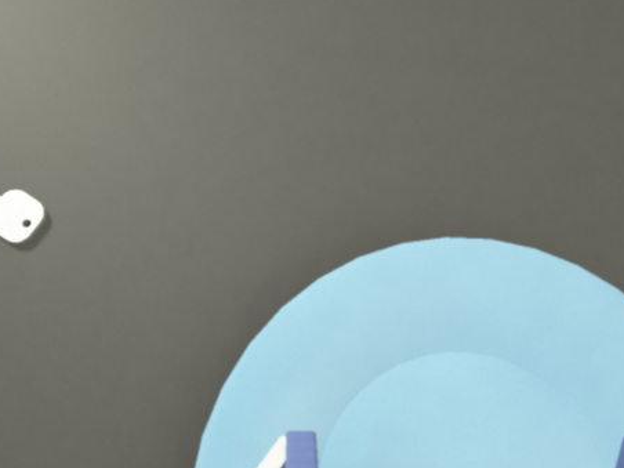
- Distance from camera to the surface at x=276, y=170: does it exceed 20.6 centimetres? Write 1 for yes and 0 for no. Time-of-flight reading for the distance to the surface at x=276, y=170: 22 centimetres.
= 1
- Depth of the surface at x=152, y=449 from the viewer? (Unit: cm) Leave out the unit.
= 18.4
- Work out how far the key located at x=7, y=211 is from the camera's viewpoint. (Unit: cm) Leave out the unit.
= 20
